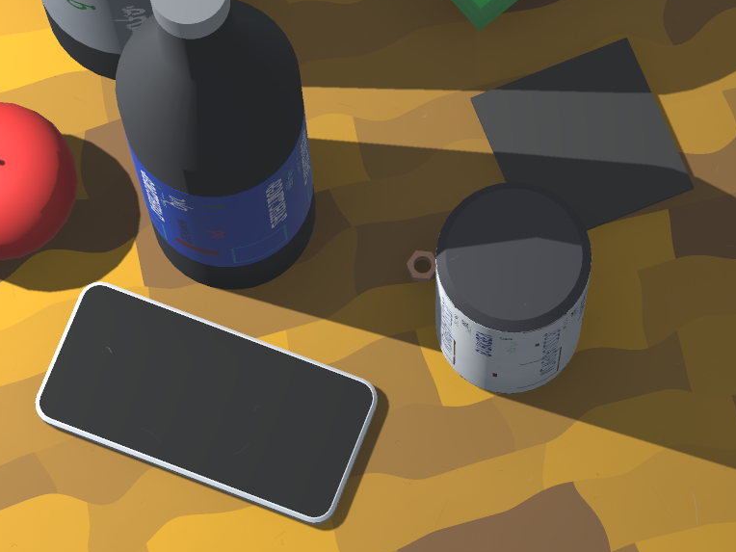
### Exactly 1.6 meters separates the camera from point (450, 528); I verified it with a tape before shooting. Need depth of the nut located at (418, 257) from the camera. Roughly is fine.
1.6 meters

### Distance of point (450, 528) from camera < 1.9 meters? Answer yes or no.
yes

